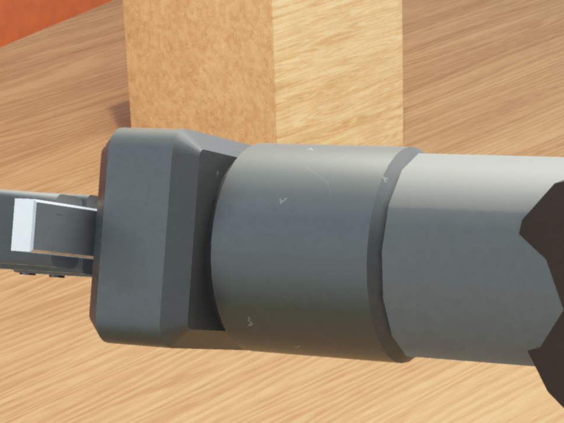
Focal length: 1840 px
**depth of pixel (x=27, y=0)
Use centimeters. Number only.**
437.6

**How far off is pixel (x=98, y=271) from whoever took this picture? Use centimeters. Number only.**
42.8

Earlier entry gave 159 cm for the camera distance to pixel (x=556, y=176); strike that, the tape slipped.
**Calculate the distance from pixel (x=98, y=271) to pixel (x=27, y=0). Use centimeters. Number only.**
402.2

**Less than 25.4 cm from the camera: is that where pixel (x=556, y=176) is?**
no

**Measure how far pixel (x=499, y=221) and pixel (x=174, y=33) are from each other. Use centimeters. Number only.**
303.6

